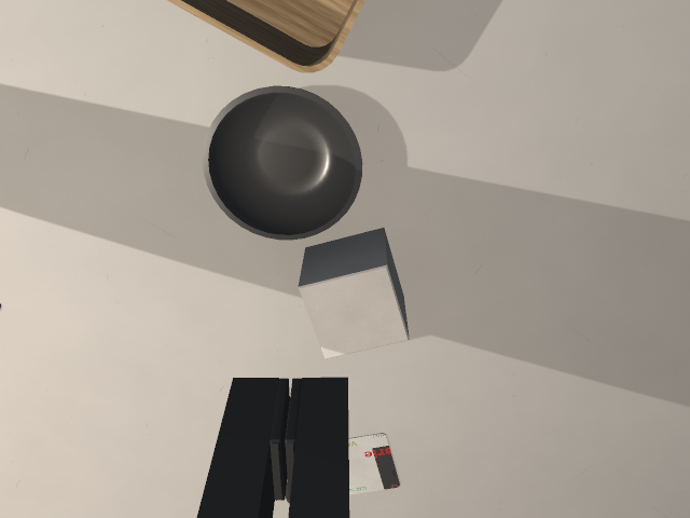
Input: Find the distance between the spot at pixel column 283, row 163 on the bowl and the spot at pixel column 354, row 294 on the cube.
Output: about 8.1 centimetres
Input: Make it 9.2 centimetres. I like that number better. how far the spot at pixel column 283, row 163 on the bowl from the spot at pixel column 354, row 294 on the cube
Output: about 8.1 centimetres
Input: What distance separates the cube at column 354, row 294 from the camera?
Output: about 30.9 centimetres
